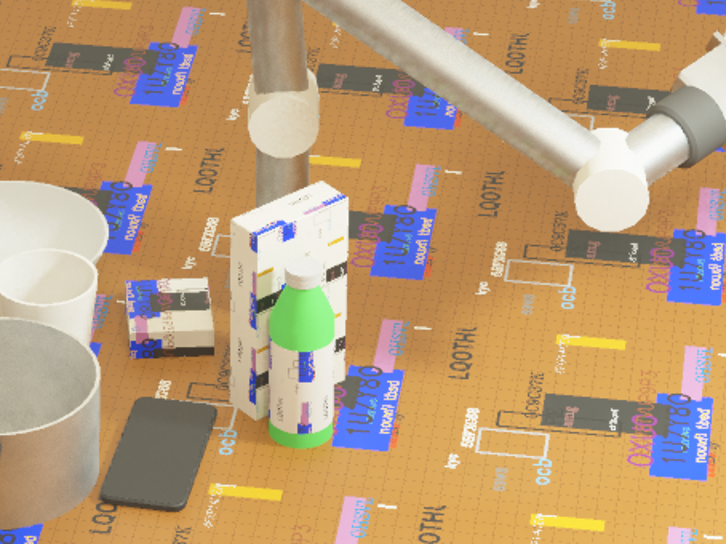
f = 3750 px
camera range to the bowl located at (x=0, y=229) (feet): 11
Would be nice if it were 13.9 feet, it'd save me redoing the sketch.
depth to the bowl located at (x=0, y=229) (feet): 11
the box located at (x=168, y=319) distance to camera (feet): 10.6
